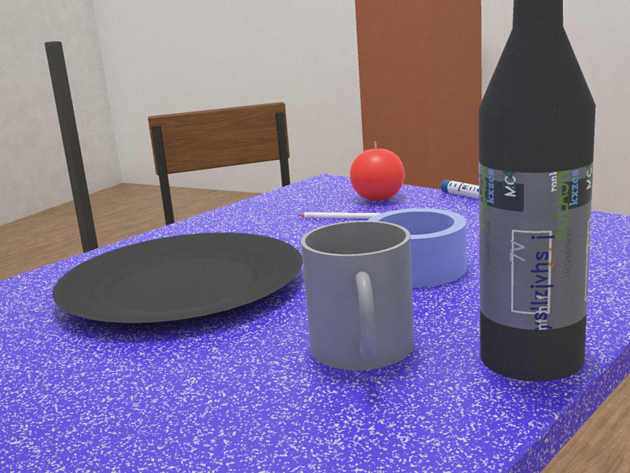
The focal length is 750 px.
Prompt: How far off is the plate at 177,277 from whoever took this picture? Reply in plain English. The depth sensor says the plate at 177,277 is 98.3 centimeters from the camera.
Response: The depth is 98.3 centimeters.

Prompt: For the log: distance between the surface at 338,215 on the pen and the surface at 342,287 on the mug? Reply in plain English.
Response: It comes to 50.5 centimeters.

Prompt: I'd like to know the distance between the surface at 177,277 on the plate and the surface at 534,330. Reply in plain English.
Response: It comes to 49.6 centimeters.

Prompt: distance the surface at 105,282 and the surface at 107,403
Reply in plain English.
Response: Straight line: 30.4 centimeters.

